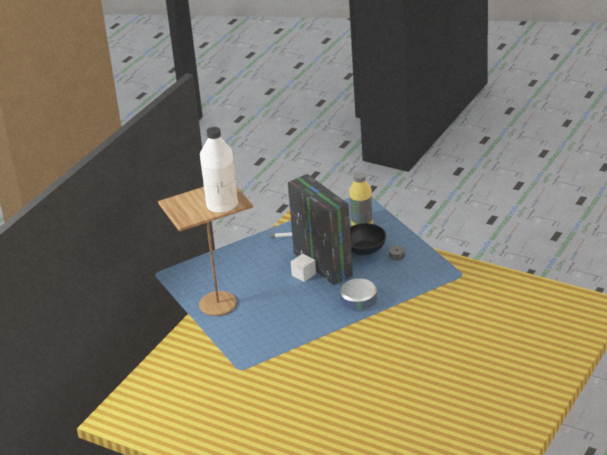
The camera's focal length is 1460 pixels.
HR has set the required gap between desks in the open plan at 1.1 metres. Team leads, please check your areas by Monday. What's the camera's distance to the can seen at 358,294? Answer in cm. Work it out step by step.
Real size: about 8.2 cm
Edges: (340, 294), (376, 294)
Size in pixels = 376 - 340 = 36 px
Distance = focal length * real size / size in pixels = 1460 * 8.2 / 36 = 332.6 cm
